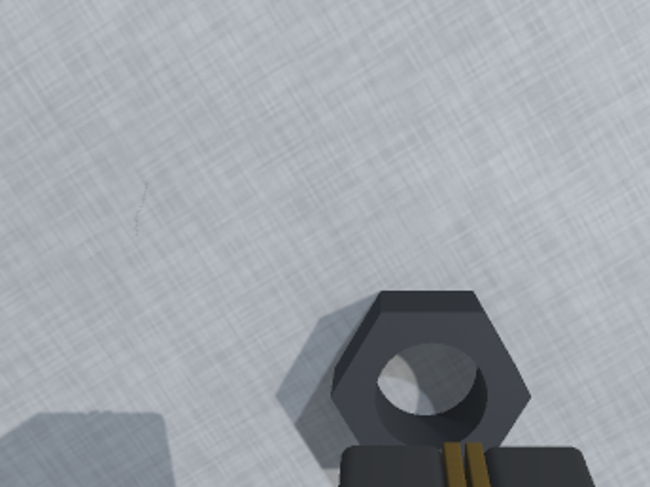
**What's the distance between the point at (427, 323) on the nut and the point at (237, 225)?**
5.2 cm

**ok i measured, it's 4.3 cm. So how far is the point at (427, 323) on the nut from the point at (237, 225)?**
4.3 cm

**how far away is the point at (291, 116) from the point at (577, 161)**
5.6 cm

